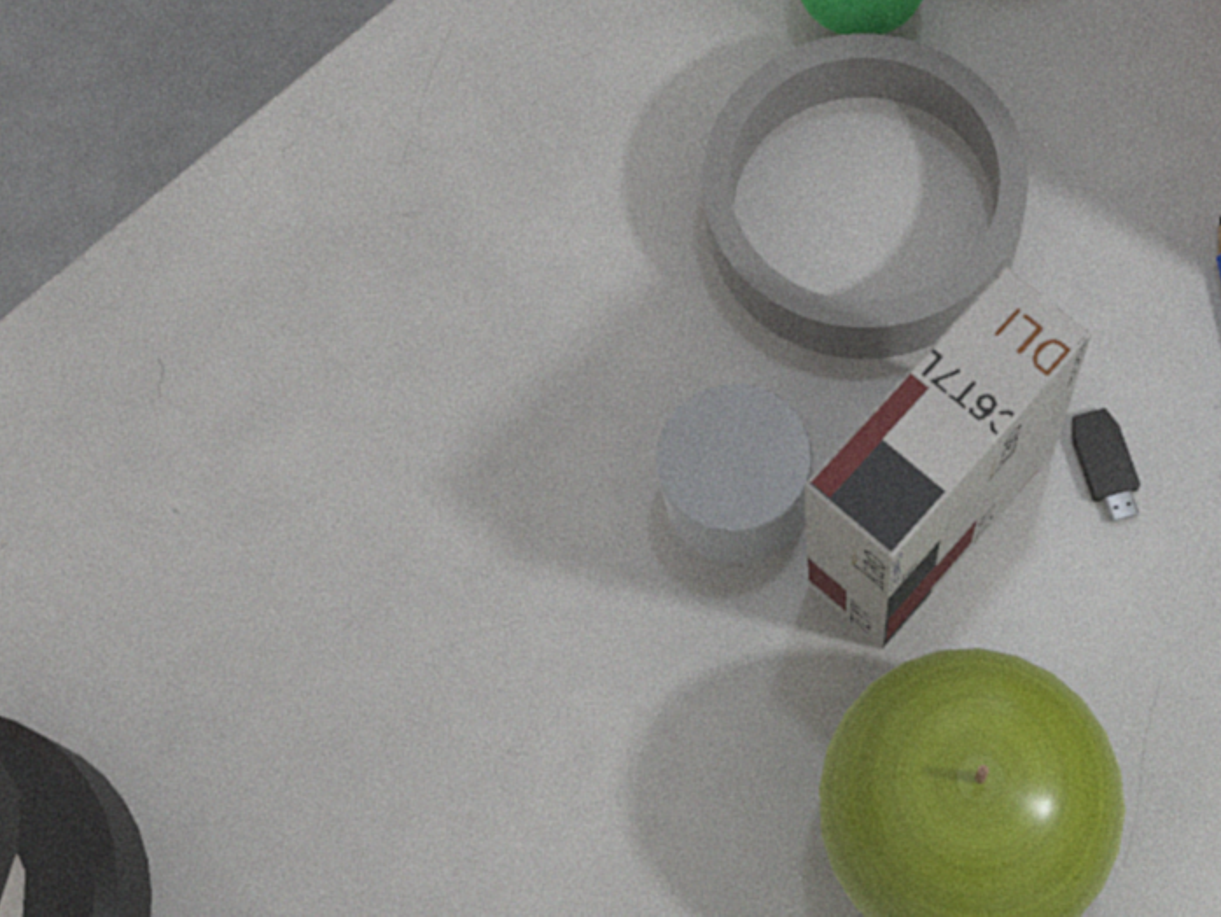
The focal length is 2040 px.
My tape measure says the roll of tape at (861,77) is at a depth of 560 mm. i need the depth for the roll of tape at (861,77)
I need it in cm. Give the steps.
Distance ≈ 56.0 cm (your figure)
No estimate is needed, so the answer is 56.0 cm.
